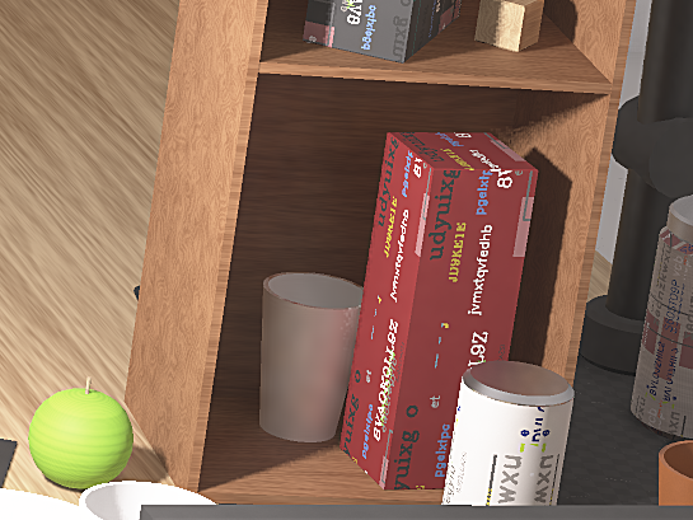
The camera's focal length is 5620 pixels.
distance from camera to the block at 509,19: 3.4 m
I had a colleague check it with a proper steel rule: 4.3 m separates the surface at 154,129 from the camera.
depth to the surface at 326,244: 3.7 m
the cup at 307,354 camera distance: 3.6 m
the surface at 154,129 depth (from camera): 4.3 m
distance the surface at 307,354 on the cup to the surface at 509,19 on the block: 0.3 m
